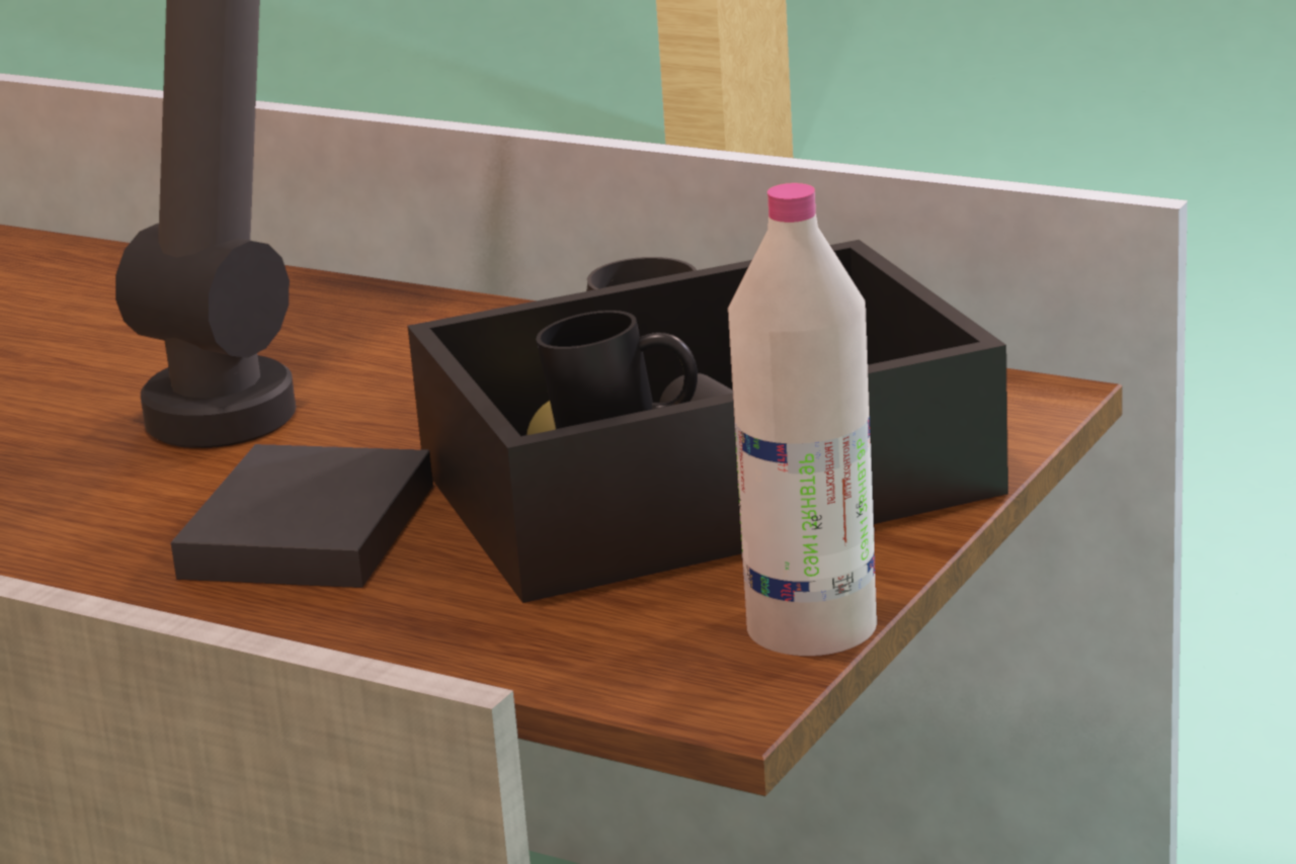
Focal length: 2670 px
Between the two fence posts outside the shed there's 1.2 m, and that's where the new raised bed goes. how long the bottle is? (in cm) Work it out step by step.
Depth ≈ 173.2 cm
Endpoints: (792, 183), (809, 654)
Apparent size = √((809 - 792)² + (654 - 183)²) = 471 px
Physical size = depth · apparent size / focal length = 173.2 · 471 / 2670 = 30.6 cm
